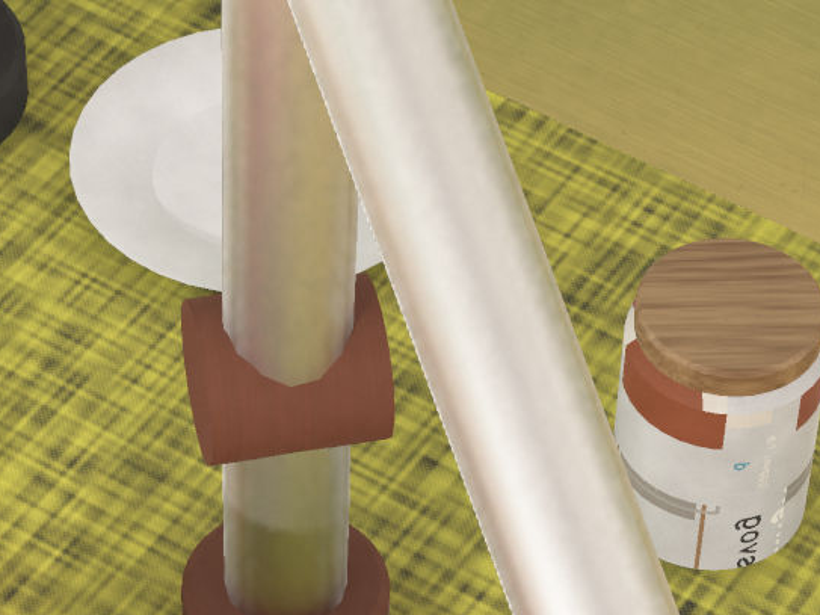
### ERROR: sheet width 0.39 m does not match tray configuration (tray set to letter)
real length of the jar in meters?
It comes to about 0.14 m.

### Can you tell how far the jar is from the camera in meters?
Estimated at 1.61 m.

